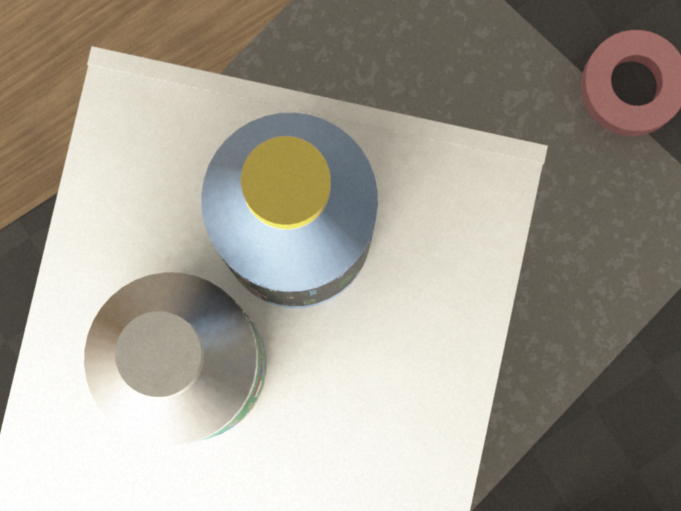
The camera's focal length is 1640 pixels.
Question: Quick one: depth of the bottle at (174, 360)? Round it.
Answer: ~57 cm

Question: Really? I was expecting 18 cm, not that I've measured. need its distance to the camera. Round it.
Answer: ~57 cm

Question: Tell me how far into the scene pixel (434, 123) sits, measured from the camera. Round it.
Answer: ~72 cm

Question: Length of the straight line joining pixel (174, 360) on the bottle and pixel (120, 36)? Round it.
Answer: ~129 cm

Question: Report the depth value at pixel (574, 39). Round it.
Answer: ~103 cm

